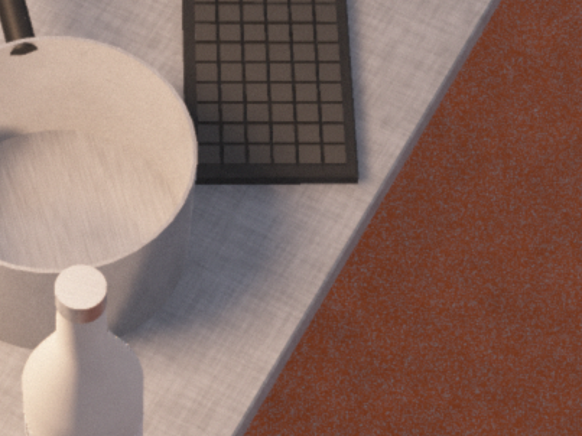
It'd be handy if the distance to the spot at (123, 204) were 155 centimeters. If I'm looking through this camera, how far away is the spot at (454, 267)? ~262 centimeters
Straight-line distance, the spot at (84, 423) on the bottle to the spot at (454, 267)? ~125 centimeters
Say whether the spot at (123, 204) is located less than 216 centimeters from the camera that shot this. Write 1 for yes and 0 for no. 1
